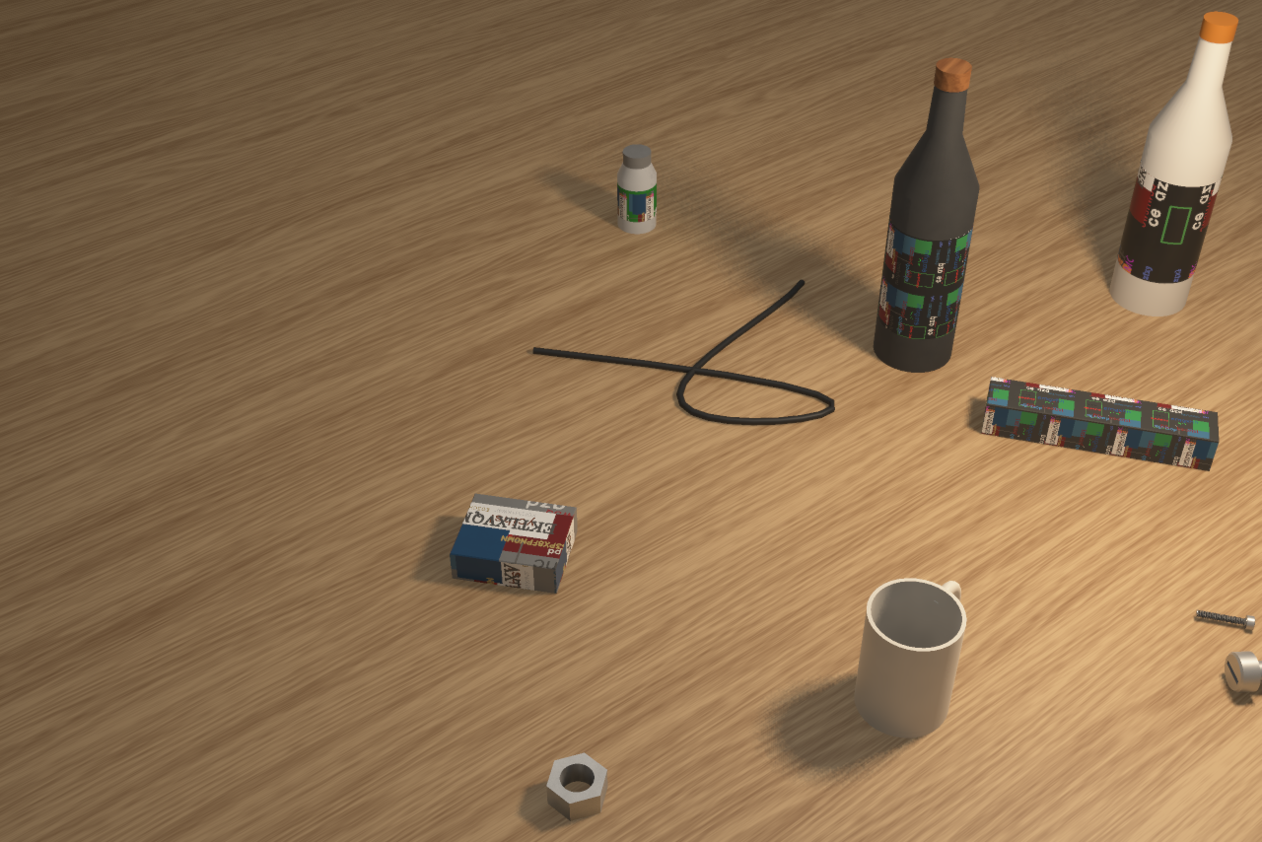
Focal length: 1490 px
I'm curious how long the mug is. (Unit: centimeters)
11.6 cm

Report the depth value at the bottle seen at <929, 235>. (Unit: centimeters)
133.4 cm

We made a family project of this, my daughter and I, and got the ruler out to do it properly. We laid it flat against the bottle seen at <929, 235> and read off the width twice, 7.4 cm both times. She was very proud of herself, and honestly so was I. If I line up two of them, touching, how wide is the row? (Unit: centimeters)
14.8 cm

